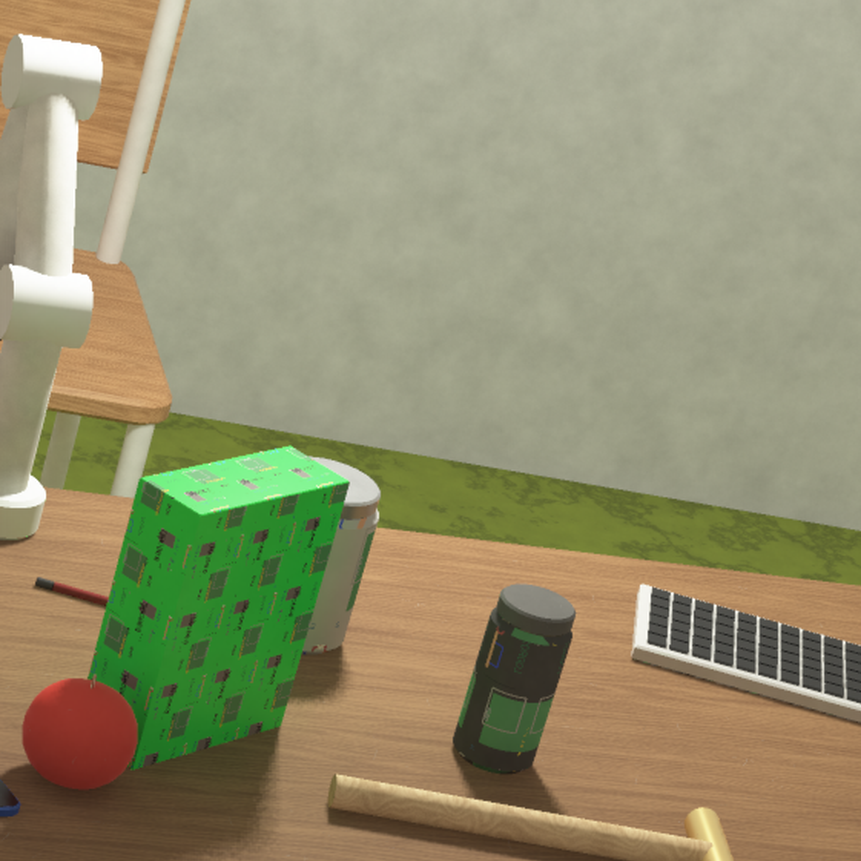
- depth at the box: 2.89m
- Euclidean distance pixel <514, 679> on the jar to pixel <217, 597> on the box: 0.26m
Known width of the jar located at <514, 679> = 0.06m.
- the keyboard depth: 3.19m
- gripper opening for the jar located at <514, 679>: 0.06m
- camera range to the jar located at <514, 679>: 2.87m
